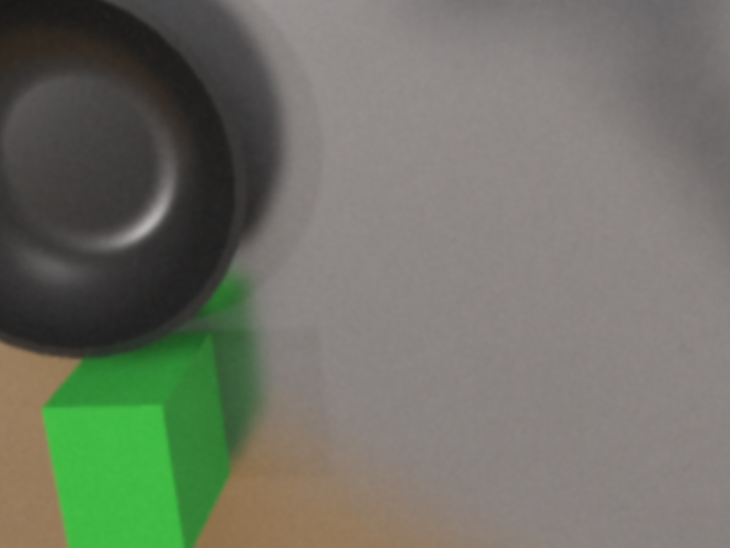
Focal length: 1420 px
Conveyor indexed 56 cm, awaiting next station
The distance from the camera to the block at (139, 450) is 36.2 cm.
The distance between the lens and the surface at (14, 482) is 43 cm.
